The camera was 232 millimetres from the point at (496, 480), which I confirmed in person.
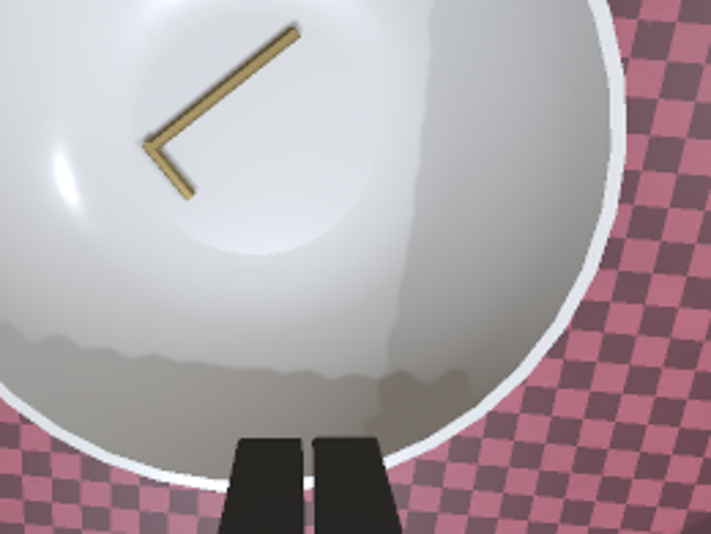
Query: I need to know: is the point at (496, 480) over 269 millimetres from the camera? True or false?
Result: false
